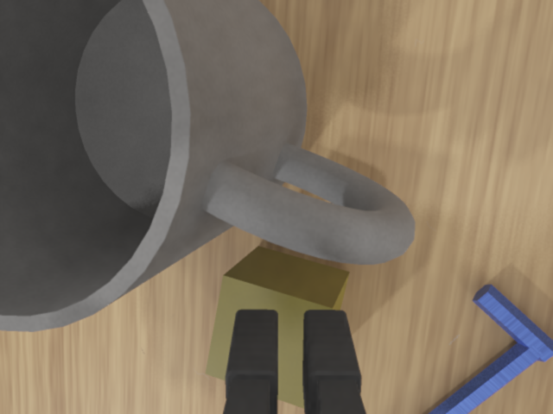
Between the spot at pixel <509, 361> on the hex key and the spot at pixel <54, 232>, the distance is 127 mm.
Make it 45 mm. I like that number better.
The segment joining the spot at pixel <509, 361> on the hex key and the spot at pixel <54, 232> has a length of 127 mm.
